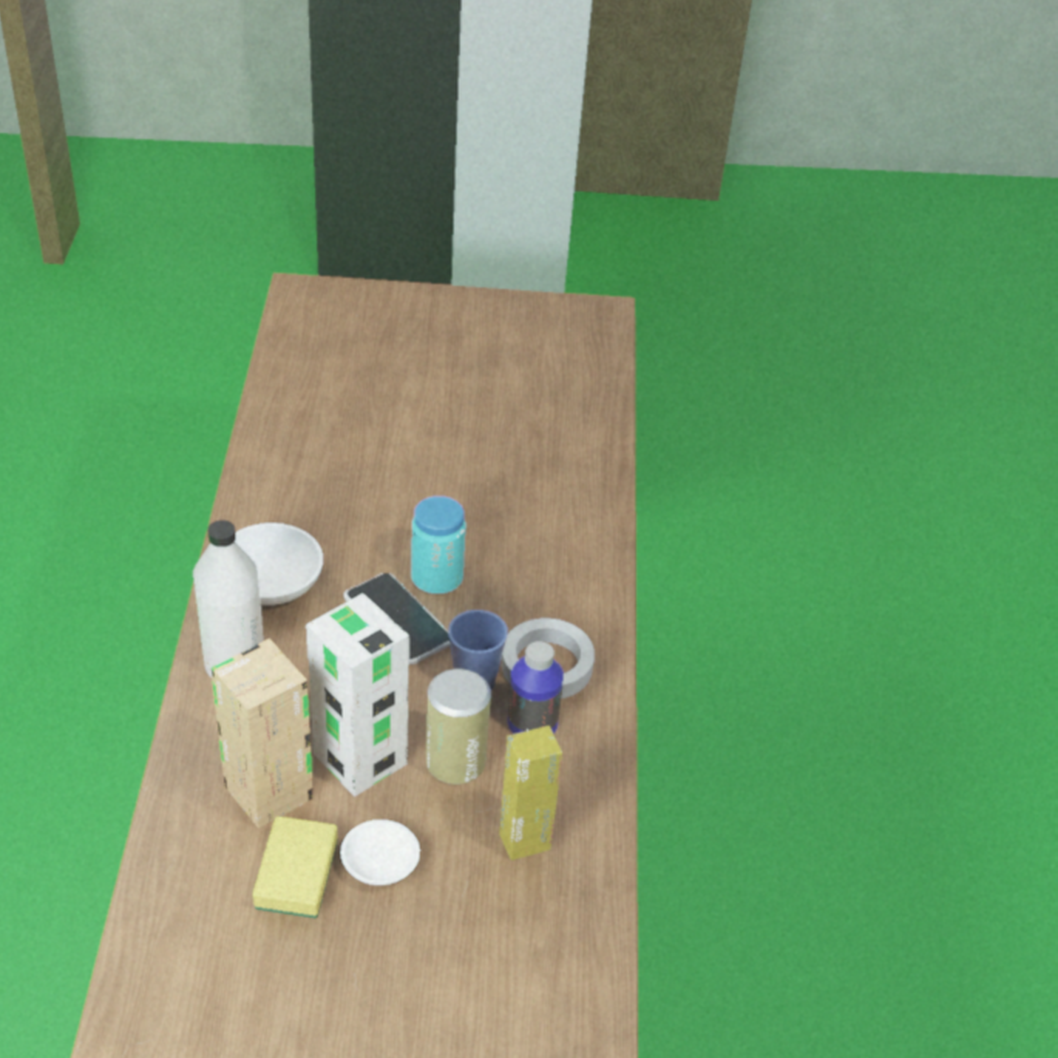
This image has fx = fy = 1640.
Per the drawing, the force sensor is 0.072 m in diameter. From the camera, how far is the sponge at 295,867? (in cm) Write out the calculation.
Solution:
Real size ≈ 6.9 cm
Endpoints: (263, 859), (328, 875)
Size in the image = √((328 - 263)² + (875 - 859)²) = 67 px
Distance from the camera = focal length × real size / size in the image = 1640 × 6.9 / 67 = 168.9 cm
